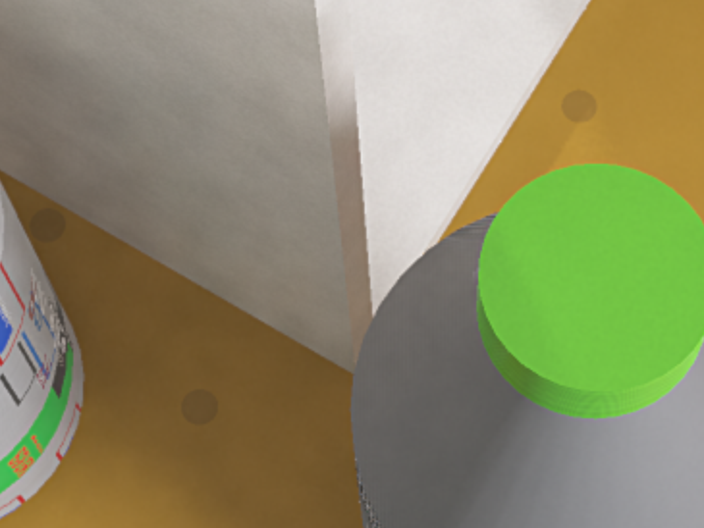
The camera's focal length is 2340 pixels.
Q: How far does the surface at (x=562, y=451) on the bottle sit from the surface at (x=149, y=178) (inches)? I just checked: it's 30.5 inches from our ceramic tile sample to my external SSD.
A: 6.5
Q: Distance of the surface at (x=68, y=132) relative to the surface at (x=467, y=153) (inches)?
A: 3.8
